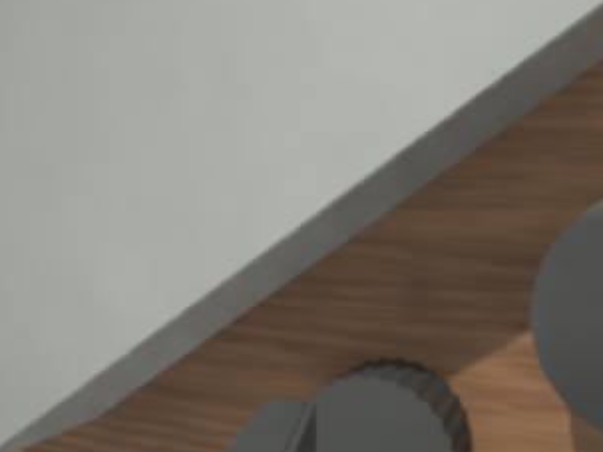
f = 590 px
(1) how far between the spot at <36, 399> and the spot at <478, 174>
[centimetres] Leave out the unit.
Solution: 15.8
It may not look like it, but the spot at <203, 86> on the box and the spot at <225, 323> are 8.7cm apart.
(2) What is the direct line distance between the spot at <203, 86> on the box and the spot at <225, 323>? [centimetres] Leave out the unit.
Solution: 8.7
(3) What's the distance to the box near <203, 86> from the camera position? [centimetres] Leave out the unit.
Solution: 16.6
